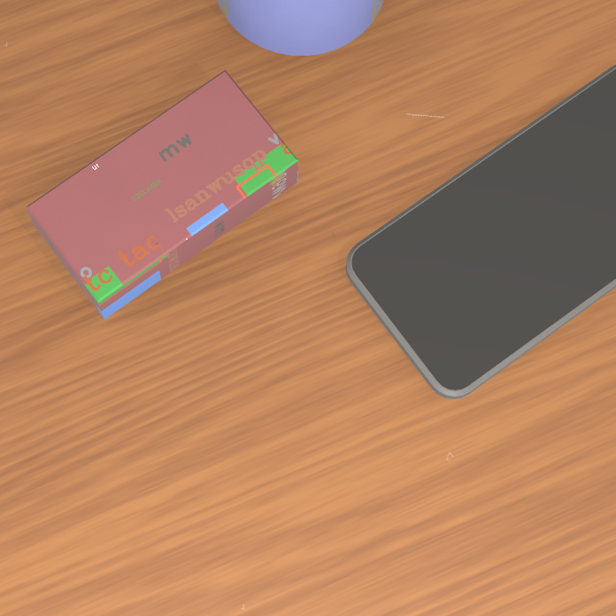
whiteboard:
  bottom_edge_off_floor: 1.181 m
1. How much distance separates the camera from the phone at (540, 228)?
approximately 0.622 m
